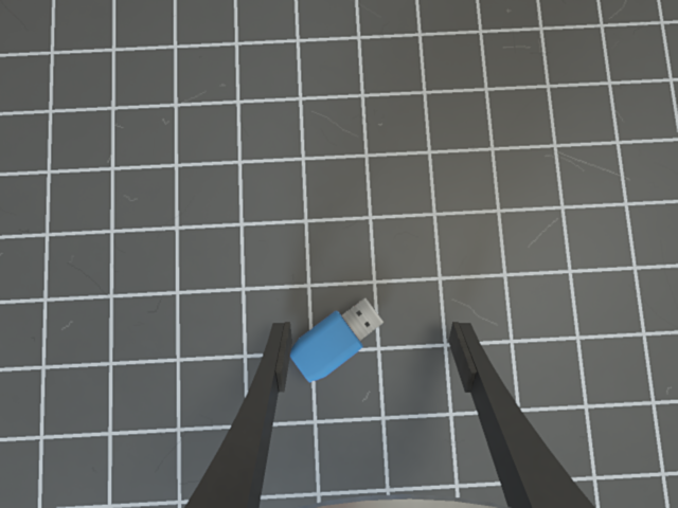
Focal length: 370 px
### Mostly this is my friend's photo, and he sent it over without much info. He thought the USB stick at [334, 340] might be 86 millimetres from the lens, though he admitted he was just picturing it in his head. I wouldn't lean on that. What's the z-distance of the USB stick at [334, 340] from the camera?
~140 millimetres.

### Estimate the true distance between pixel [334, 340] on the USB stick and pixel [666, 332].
~136 millimetres.

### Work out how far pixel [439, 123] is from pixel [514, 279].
~74 millimetres.

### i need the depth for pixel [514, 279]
~152 millimetres.

